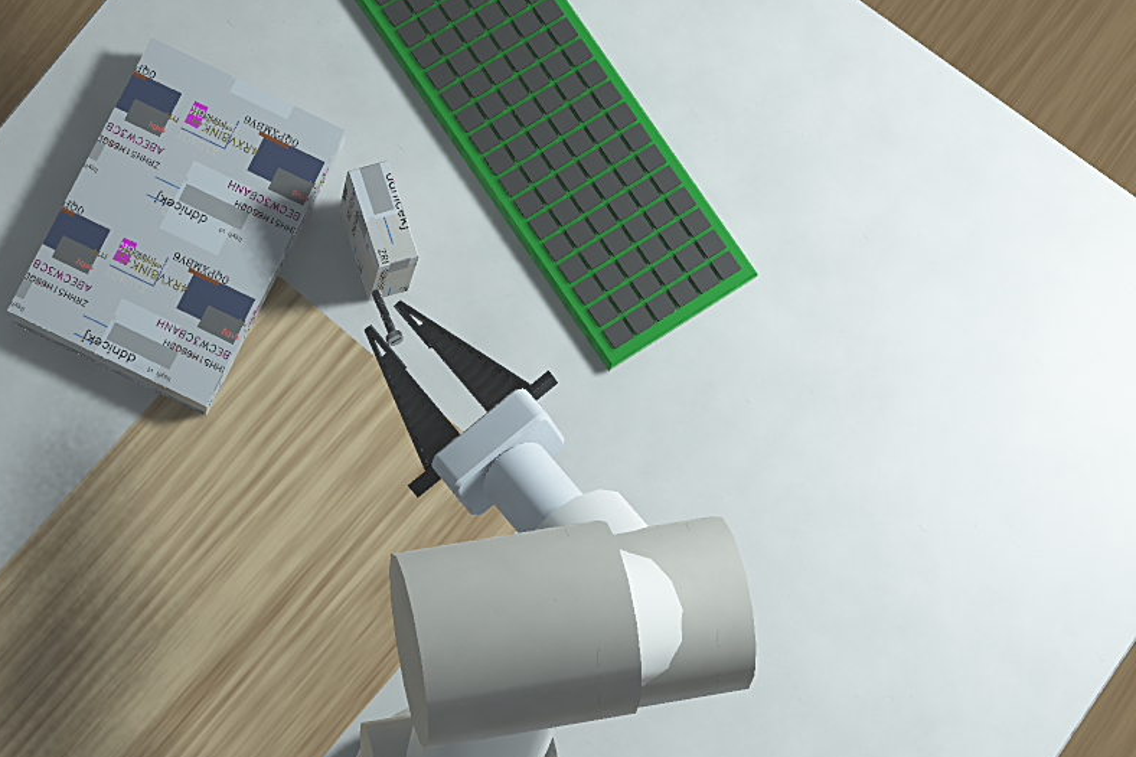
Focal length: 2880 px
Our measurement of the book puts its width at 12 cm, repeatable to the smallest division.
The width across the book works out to 12 cm.
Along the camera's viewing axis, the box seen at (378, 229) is 152 cm out.
